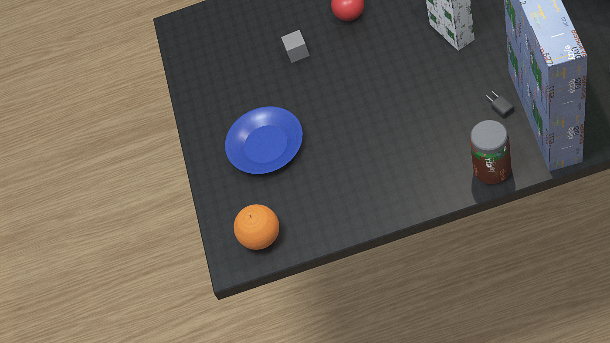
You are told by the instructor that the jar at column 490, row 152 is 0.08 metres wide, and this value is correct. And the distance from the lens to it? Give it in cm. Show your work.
Real size = 8.0 cm (as stated)
Endpoints: (471, 153), (509, 150)
Size in the image = sqrt((509 - 471)**2 + (153 - 150)**2) = 38 px
Focal length ~ 960 px
Distance from the camera = focal length * real size / size in the image = 960 * 8.0 / 38 = 202.1 cm
